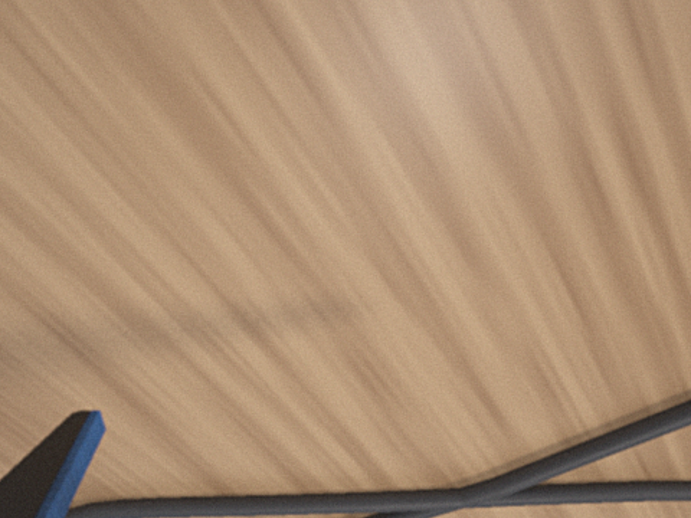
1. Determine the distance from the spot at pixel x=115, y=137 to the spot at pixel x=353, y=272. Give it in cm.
approx 5.6 cm
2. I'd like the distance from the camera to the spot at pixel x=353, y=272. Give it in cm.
I'd estimate 13.5 cm.
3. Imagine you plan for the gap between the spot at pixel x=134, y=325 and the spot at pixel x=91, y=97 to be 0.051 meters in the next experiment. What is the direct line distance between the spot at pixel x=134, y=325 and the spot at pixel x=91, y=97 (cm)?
About 5.5 cm apart.
